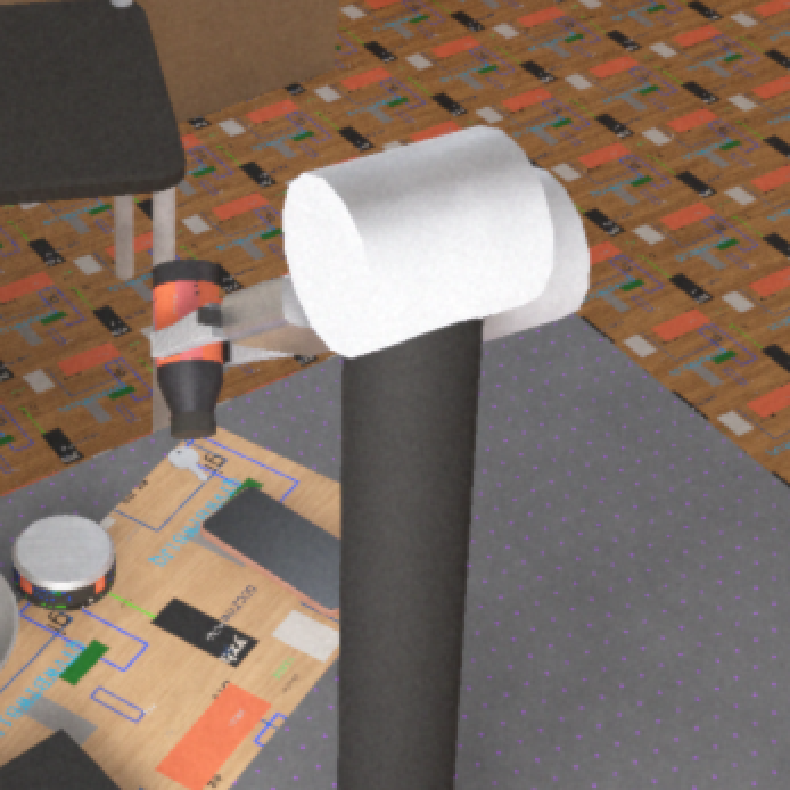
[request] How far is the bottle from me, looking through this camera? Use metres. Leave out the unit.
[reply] 1.27
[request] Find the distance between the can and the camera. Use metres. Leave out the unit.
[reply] 1.58
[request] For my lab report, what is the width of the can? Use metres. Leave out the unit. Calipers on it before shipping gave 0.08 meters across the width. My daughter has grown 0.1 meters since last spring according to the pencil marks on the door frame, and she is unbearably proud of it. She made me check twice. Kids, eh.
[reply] 0.08
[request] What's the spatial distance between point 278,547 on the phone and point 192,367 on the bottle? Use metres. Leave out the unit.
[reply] 0.4
